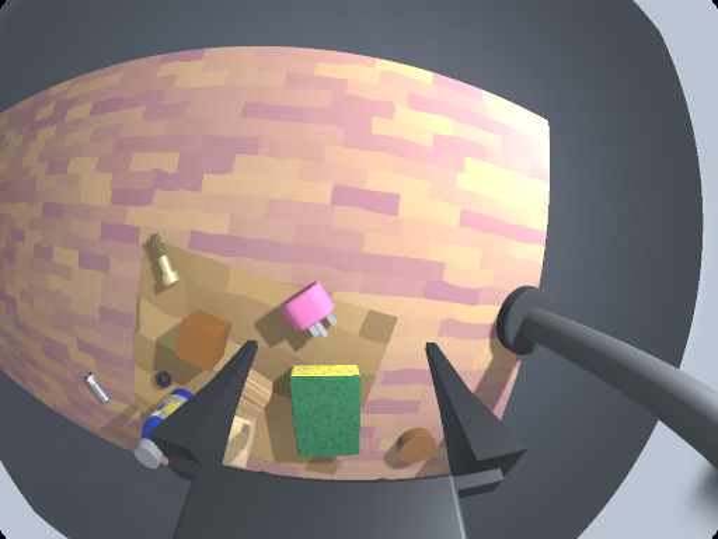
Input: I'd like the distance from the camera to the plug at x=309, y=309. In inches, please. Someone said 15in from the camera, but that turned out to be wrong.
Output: 9.7
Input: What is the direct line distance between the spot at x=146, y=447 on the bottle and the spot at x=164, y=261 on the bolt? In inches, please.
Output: 7.5
